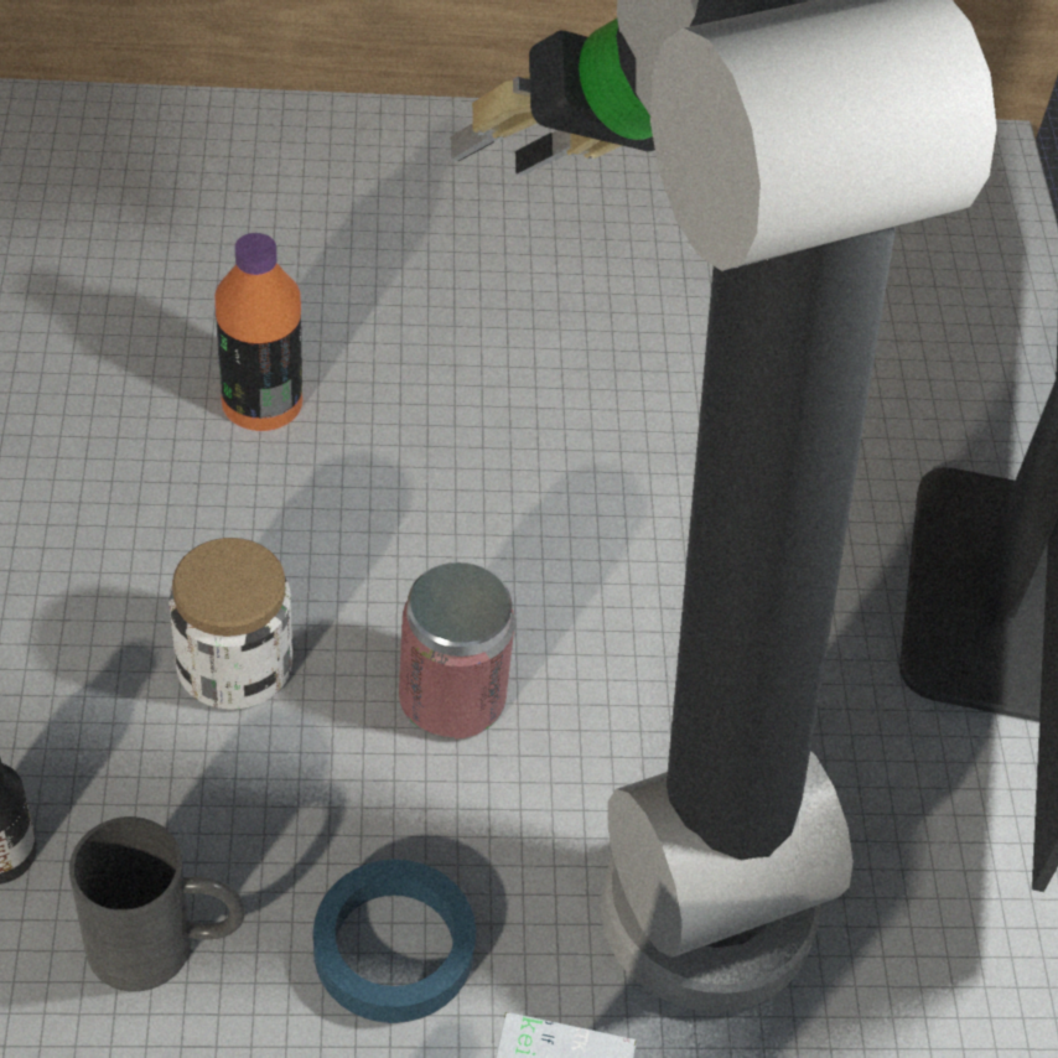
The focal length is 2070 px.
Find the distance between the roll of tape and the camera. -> 4.4 ft
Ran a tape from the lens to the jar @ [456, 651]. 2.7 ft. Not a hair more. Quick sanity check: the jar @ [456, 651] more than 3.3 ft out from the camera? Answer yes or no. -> no
